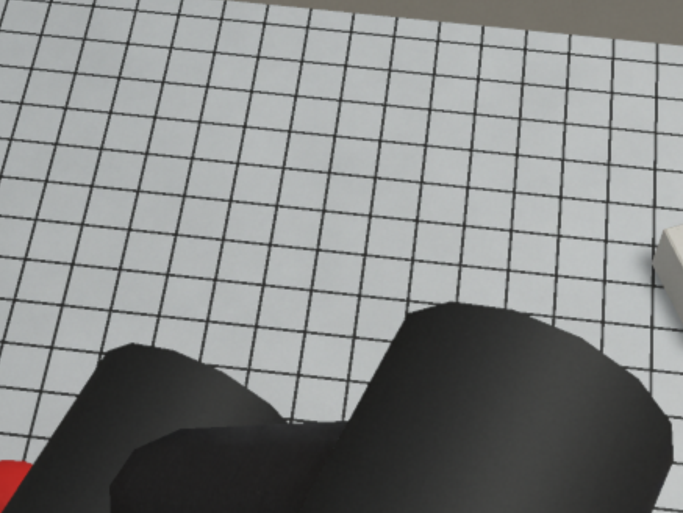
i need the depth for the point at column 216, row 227 71.6 cm
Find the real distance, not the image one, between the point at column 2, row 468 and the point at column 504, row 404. 31.4 cm
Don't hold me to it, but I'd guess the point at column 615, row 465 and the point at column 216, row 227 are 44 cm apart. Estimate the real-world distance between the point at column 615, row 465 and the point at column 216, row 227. 40.3 cm
